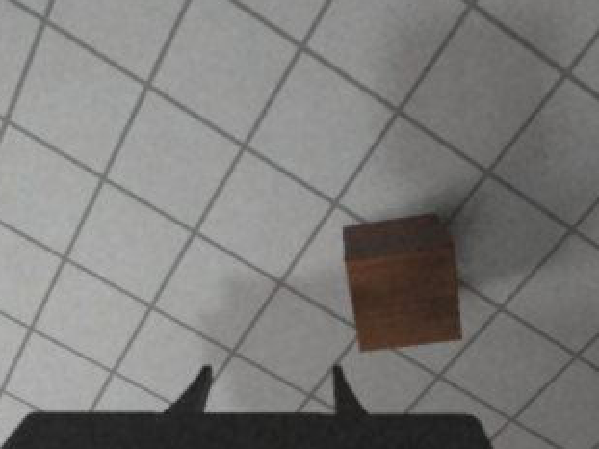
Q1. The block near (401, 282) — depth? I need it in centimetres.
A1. approximately 15.3 cm

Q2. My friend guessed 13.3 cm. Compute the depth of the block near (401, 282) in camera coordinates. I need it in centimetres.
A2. approximately 15.3 cm

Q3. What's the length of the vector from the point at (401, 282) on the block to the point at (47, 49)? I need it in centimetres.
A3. approximately 12.9 cm

